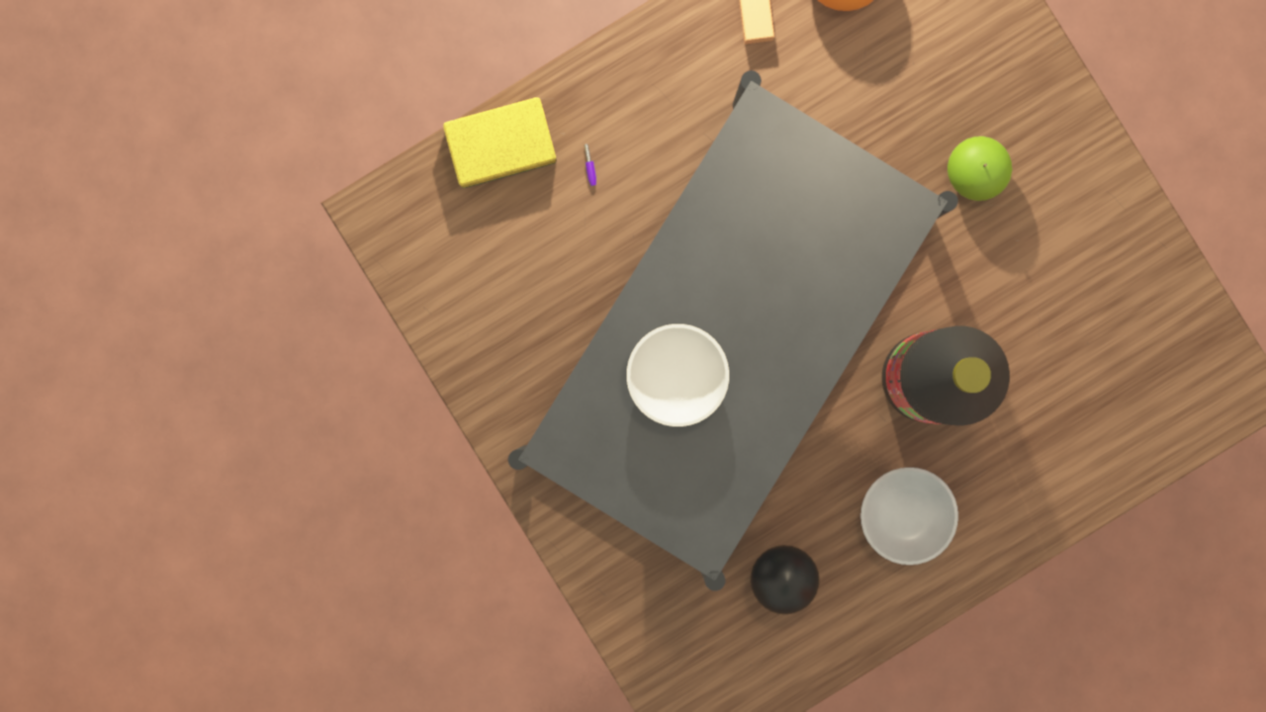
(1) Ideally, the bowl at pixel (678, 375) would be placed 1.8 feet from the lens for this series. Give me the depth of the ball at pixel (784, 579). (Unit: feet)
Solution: 7.2 feet
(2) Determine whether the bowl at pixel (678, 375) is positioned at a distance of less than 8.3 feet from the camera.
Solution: Yes
